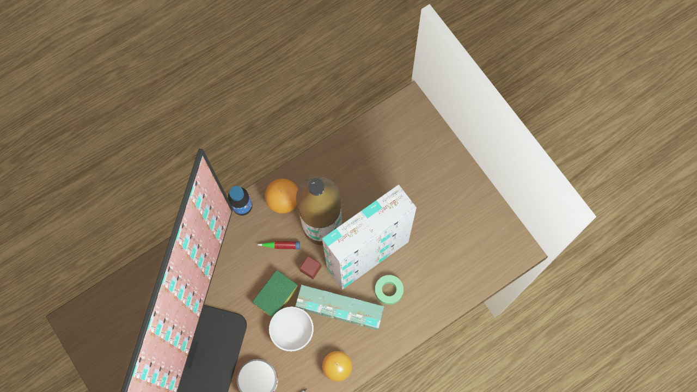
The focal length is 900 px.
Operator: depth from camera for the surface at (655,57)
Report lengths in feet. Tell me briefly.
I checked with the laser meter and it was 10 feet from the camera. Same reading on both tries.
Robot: 10 feet, going by the figure you gave.
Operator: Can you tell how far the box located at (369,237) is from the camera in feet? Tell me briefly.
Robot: 5.6 feet.
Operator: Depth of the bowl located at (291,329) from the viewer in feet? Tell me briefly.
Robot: Depth: 6.4 feet.
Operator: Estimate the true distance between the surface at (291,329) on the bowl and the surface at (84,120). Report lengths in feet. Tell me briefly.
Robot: Straight line: 4.6 feet.
